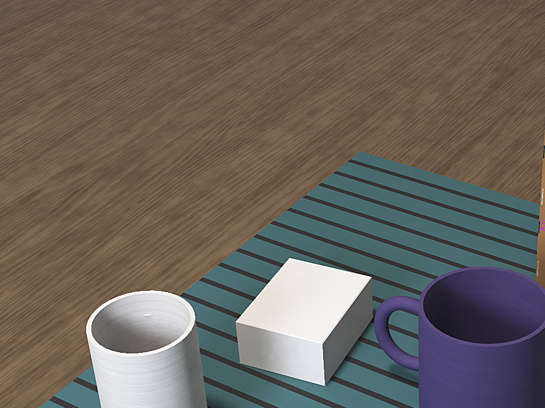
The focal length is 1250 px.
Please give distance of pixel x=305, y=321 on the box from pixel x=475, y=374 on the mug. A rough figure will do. I'd say 15 cm.
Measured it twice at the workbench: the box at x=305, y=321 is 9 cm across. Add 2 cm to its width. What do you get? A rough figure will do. It works out to 11 cm.
